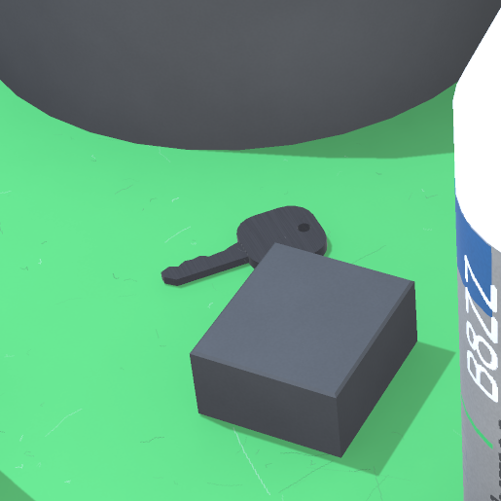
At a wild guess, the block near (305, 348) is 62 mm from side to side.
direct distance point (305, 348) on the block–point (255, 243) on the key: 73 mm
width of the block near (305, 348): 51 mm
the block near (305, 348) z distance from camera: 533 mm
